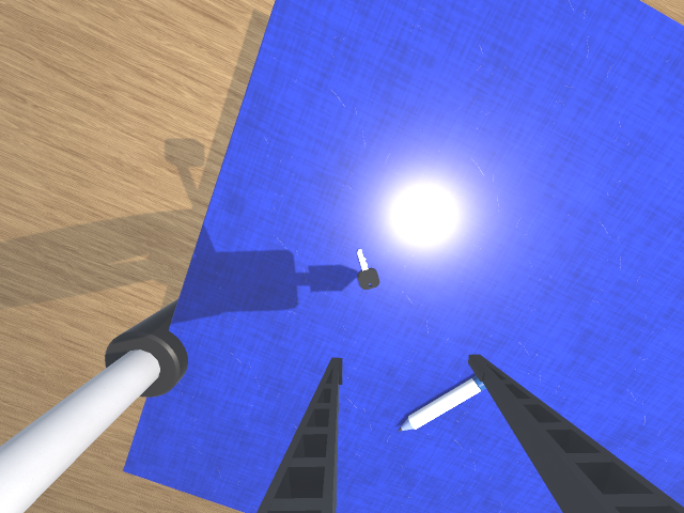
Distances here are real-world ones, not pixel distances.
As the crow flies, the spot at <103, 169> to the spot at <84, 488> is 172.6 cm.
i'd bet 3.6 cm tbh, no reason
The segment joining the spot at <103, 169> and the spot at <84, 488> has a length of 172.6 cm.
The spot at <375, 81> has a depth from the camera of 26 cm.
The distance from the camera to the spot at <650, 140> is 26.9 cm.
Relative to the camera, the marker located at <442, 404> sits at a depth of 32.6 cm.
